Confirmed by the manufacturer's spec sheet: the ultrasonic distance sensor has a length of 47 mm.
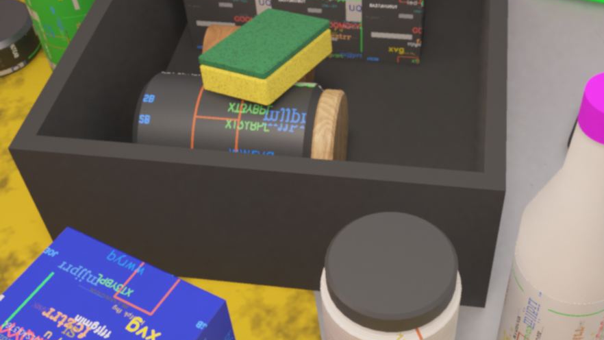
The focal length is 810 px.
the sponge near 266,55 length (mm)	95
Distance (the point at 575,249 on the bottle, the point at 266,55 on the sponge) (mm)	255
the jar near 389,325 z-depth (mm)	383
